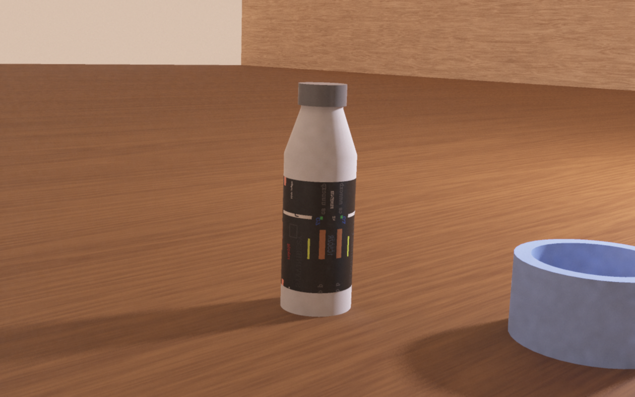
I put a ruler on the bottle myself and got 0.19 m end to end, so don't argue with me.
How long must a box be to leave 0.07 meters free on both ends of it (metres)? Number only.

0.33

